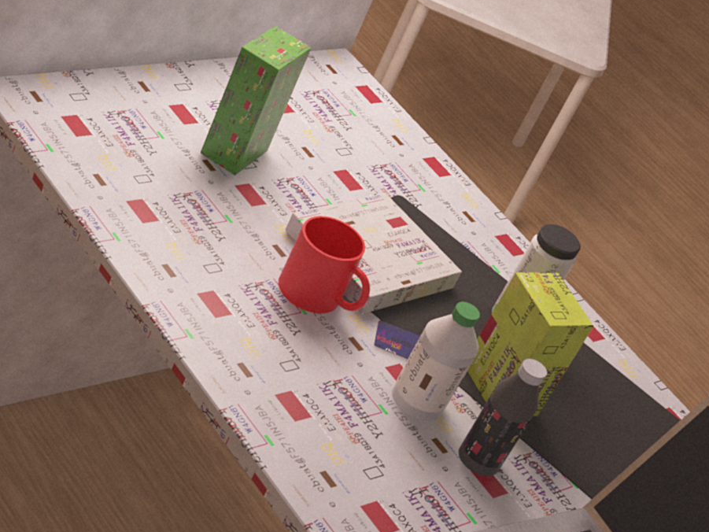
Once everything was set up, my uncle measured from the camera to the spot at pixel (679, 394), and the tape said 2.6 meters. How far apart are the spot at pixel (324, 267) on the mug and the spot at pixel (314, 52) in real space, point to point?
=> Approximately 0.48 meters
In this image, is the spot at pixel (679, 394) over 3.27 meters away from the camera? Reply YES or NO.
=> NO
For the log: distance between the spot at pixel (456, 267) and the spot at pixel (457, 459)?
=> Approximately 0.25 meters
